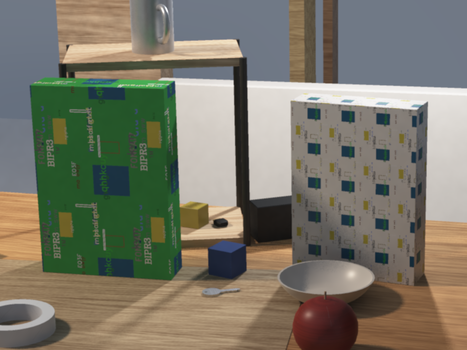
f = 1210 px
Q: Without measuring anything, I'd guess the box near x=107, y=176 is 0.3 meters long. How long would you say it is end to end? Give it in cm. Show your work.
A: Distance ≈ 179.2 cm
Edges: (102, 78), (109, 276)
Apparent span = sqrt((109 - 102)^2 + (276 - 78)^2) = 198 px
Actual span = distance * apparent span / focal length = 179.2 * 198 / 1210 = 29.3 cm
